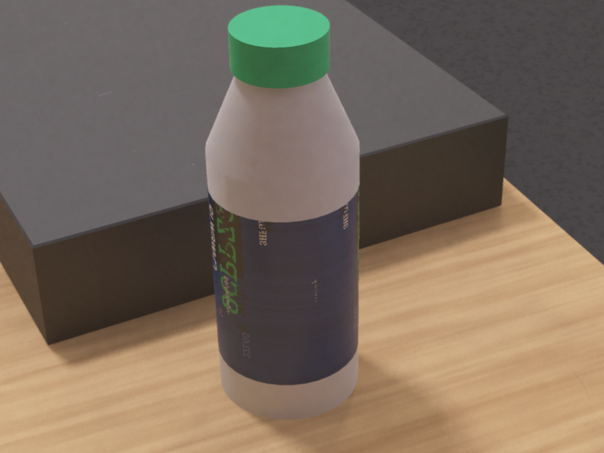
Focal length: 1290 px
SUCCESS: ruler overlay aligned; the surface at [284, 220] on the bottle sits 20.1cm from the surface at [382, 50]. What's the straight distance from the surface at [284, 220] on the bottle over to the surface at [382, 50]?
20.1cm
